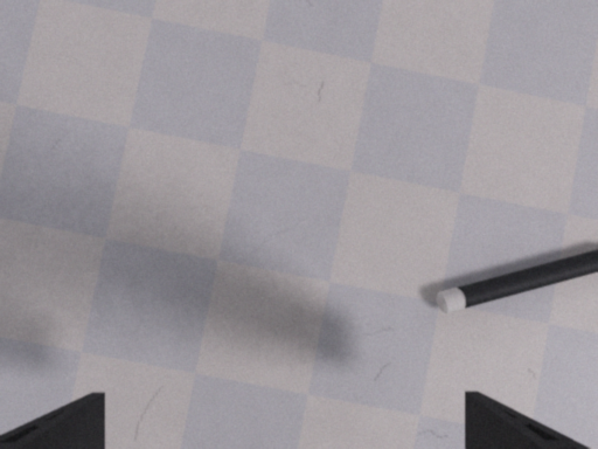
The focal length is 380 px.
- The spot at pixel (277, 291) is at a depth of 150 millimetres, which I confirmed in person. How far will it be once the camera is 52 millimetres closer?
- It works out to 98 millimetres.
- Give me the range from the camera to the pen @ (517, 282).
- The camera is 144 millimetres from the pen @ (517, 282).
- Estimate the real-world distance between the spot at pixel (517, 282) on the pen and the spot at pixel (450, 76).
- It comes to 84 millimetres.
